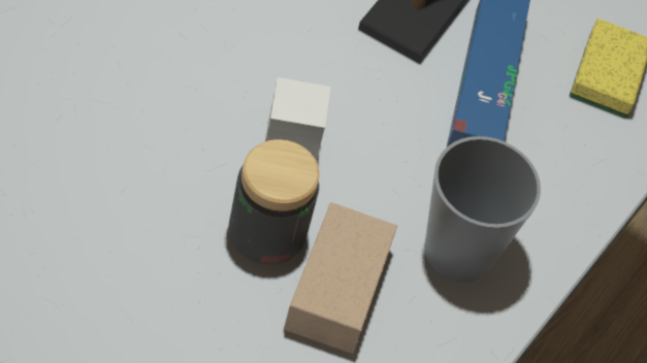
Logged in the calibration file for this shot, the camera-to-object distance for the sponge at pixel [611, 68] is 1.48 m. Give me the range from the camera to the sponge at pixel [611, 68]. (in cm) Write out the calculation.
Depth = 148.0 cm, as given
Answer: 148.0 cm
